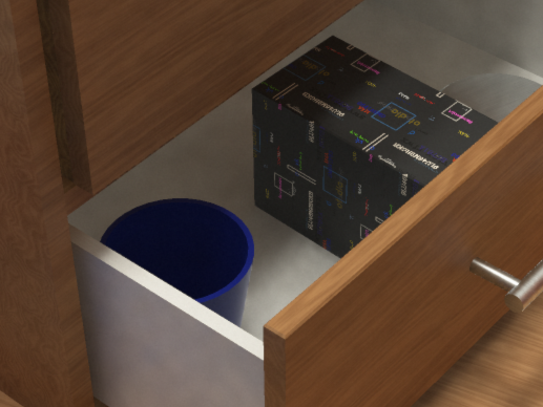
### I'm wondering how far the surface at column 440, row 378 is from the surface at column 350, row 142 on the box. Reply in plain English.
I get 13.3 centimetres.

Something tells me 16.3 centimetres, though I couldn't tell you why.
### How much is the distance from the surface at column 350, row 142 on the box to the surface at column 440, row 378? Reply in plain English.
Roughly 13.3 centimetres in a straight line.

